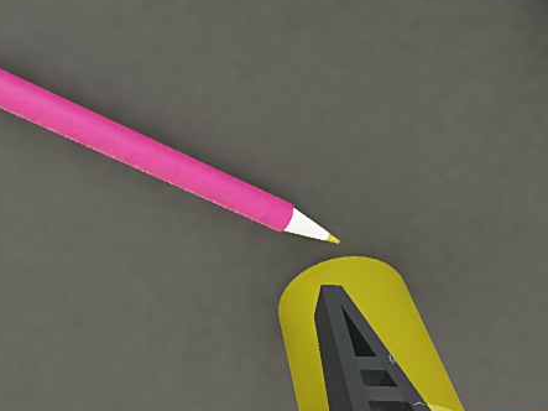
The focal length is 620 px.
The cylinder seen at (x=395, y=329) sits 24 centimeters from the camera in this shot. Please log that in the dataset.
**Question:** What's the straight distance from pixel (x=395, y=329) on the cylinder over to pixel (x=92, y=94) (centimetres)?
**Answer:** 14.1

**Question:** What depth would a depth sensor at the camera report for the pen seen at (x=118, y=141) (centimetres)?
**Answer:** 21.2

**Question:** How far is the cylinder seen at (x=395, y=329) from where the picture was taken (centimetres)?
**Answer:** 24

